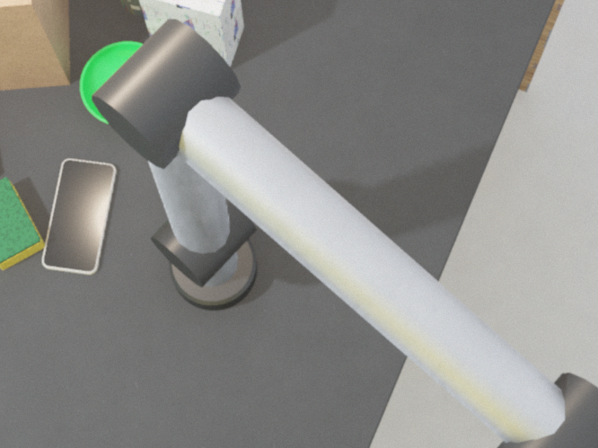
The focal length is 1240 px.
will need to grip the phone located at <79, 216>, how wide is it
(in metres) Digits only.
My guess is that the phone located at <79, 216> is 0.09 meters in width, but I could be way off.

0.07

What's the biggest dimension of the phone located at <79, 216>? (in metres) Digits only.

0.14

